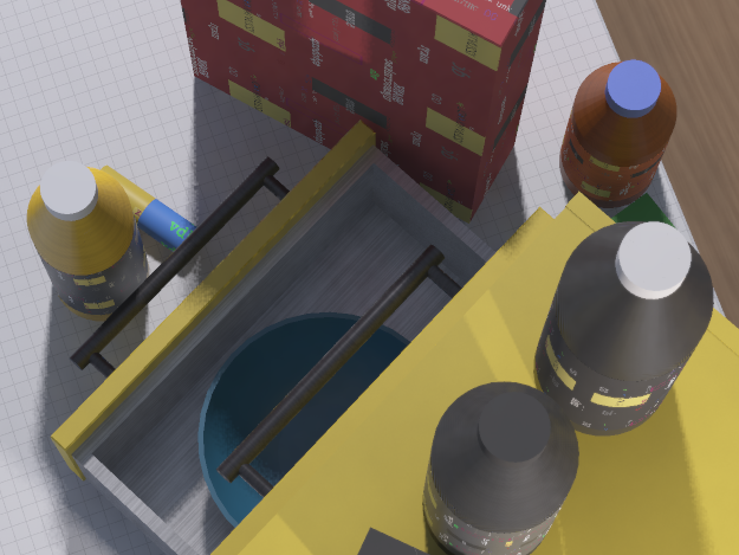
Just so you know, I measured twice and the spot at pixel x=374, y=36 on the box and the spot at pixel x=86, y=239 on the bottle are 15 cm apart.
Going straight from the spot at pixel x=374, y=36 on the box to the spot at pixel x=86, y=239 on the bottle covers 15 cm.
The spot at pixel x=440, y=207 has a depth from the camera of 99.6 cm.
